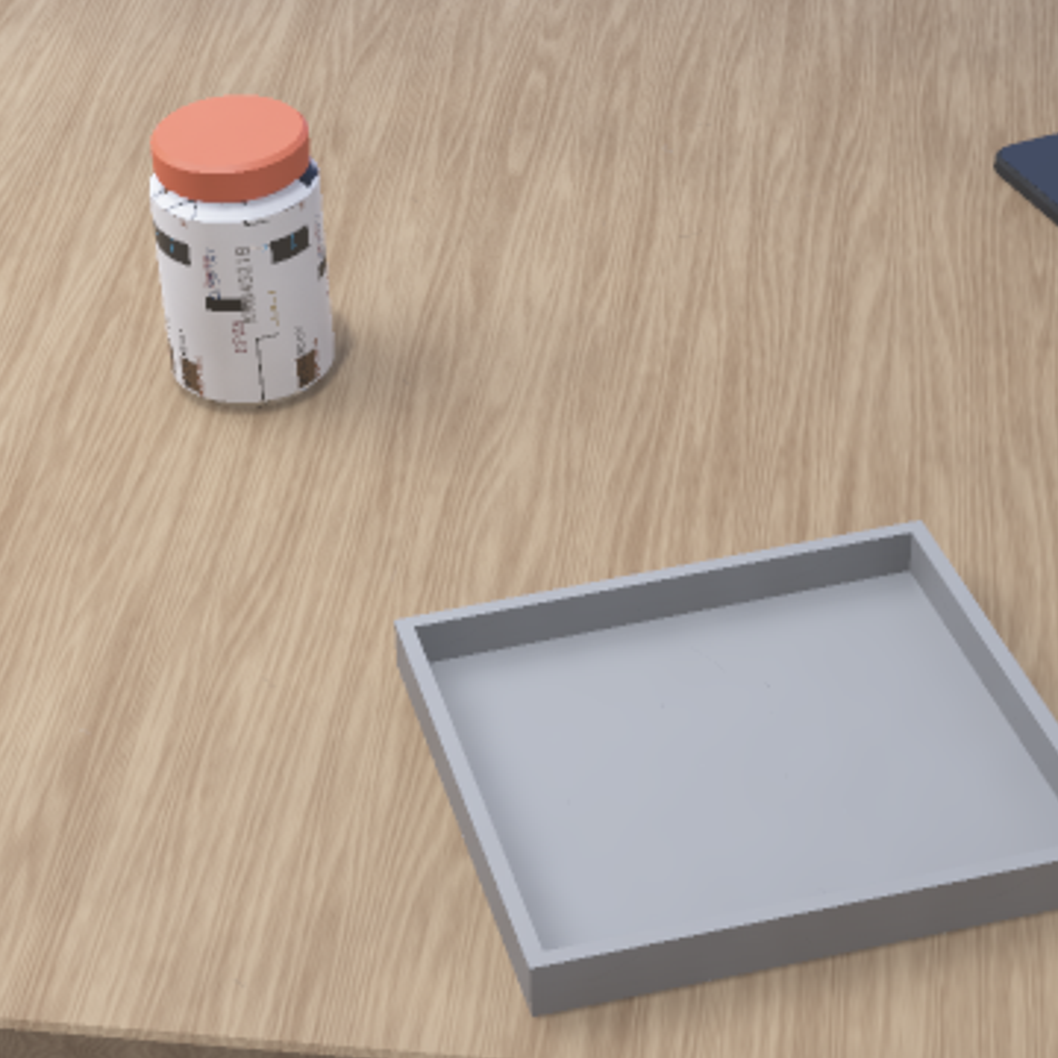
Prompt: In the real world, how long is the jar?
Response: ~11 cm

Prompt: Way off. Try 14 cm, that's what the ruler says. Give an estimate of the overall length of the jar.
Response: 14 cm

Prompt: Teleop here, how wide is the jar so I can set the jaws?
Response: ~7.6 cm

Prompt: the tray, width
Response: ~22.9 cm

